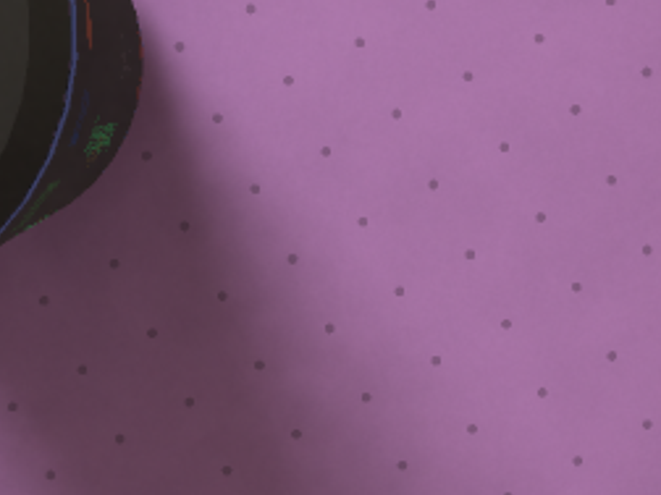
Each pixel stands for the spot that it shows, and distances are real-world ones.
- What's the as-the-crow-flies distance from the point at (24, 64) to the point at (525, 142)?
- About 5.7 inches
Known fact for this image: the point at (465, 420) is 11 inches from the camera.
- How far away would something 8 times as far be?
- 88 inches
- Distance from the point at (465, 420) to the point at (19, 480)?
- About 3.4 inches
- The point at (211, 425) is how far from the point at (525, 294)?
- About 2.5 inches
